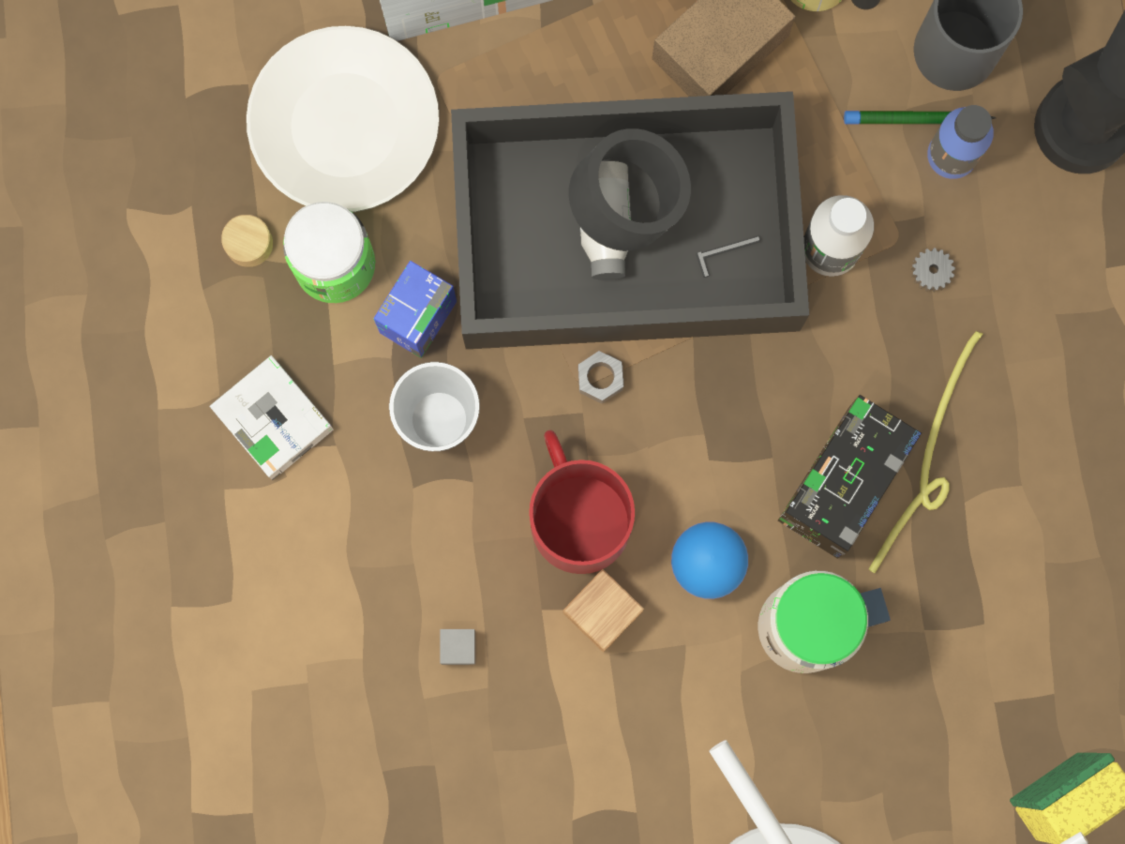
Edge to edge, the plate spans 0.17 meters.
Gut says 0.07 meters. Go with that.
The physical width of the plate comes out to 0.17 meters.
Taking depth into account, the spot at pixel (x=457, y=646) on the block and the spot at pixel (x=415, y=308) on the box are 0.29 meters apart.
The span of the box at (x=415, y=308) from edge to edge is 0.05 meters.
